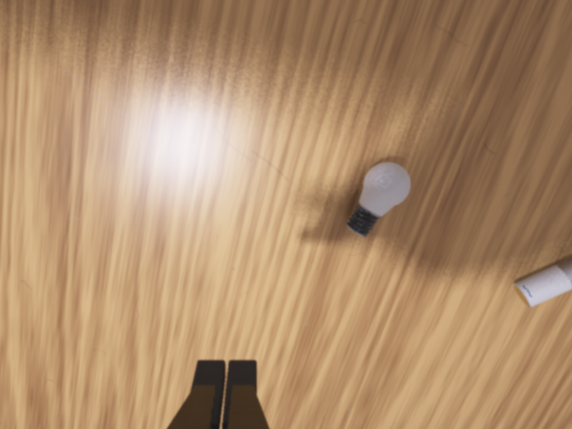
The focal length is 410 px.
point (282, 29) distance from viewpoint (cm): 20.4
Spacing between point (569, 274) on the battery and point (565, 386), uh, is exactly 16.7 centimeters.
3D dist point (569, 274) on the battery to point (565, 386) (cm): 16.7
